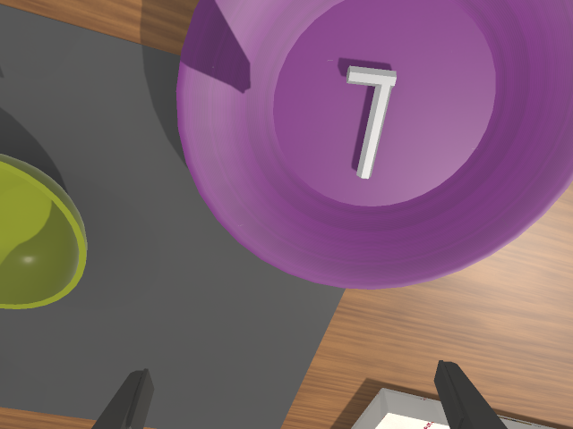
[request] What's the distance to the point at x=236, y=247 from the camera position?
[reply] About 9 inches
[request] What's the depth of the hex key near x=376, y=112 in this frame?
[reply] About 7 inches
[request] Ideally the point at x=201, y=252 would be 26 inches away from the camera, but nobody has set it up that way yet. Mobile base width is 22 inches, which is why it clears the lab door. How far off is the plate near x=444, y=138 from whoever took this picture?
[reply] About 8 inches
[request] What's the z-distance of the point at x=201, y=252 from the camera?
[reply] About 9 inches
